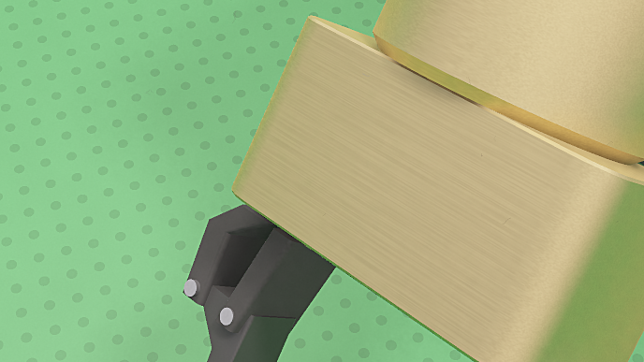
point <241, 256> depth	32.8 centimetres
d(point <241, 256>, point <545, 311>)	10.4 centimetres
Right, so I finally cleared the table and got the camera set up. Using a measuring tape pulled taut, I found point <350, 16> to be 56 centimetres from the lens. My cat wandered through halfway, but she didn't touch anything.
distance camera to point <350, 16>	56 centimetres
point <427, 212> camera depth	25.7 centimetres
